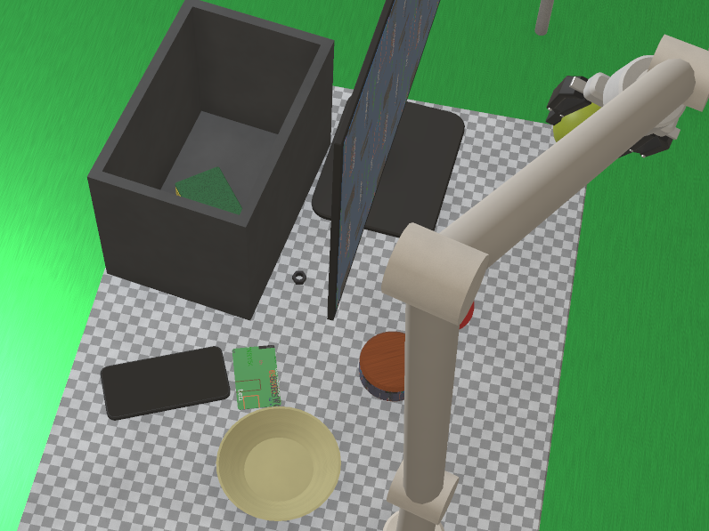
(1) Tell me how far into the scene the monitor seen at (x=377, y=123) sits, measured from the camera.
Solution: 1.75 m
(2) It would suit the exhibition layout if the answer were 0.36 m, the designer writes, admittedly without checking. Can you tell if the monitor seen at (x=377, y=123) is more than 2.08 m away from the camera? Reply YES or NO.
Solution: NO
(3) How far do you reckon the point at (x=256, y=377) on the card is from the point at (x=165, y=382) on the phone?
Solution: 0.11 m
